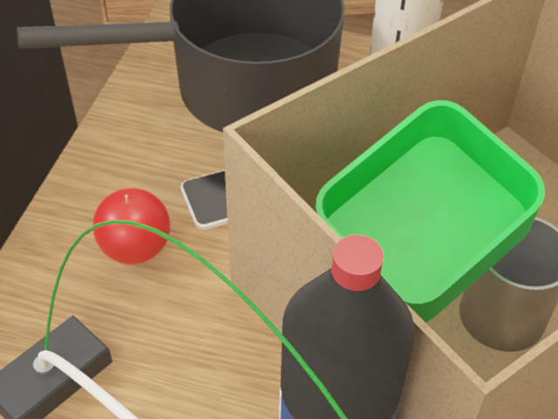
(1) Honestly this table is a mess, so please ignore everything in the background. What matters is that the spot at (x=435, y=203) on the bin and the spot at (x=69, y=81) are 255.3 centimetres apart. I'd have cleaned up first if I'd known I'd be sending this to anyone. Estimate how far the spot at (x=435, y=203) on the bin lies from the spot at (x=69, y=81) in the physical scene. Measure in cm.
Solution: 255.3
